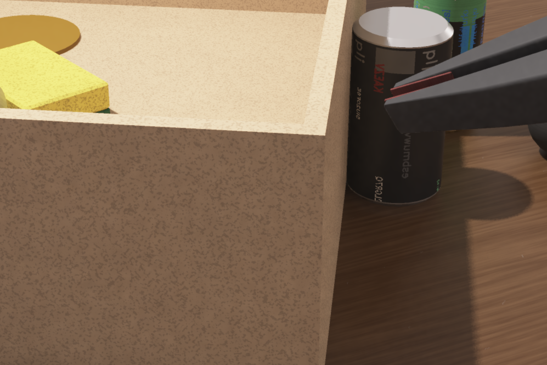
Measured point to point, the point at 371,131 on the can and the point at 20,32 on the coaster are 41.9 cm apart.
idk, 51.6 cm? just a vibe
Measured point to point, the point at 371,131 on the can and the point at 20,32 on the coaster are 41.9 cm apart.
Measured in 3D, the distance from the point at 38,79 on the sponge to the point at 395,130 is 29.8 cm.
